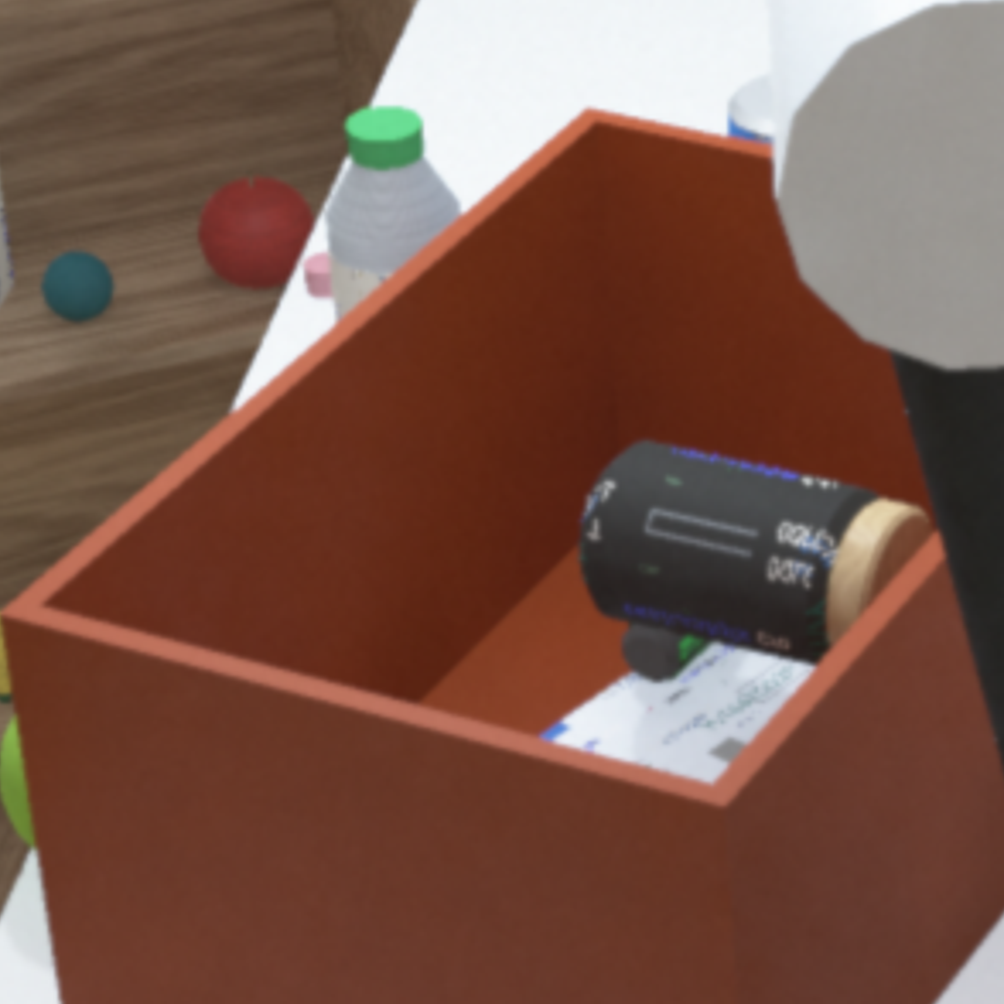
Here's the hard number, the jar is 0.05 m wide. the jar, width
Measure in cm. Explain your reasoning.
Actual span = 5.0 cm (from the question)
So the width is 5.0 cm.
